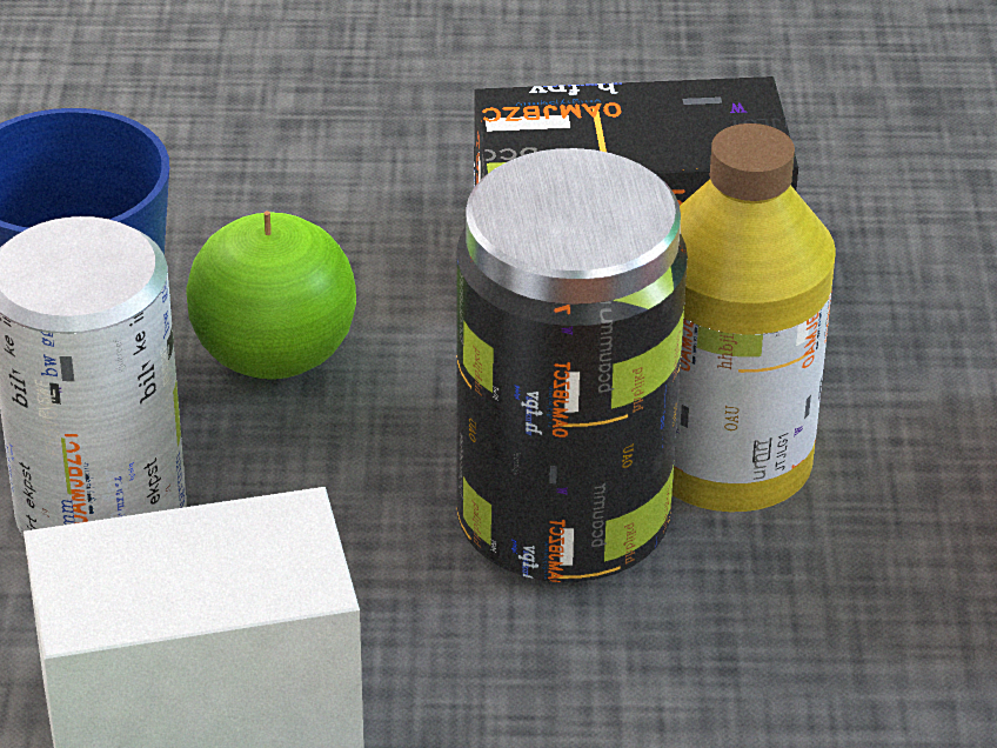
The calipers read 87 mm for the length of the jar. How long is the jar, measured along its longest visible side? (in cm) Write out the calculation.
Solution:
True size ≈ 8.7 cm (from the question)
Answer: 8.7 cm
